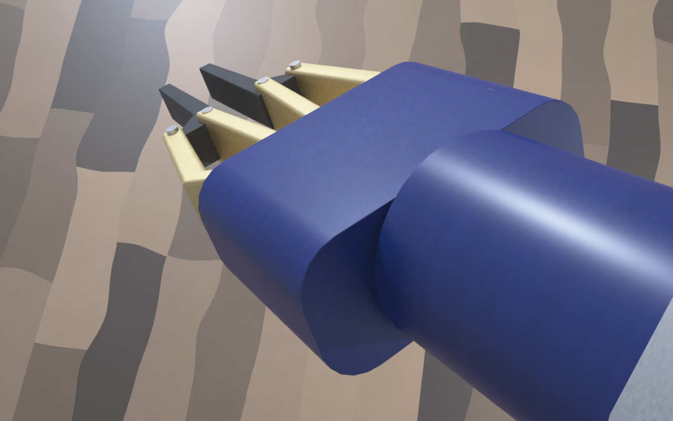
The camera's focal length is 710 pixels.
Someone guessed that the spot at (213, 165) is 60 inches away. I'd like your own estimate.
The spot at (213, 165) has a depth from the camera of 27.7 inches.
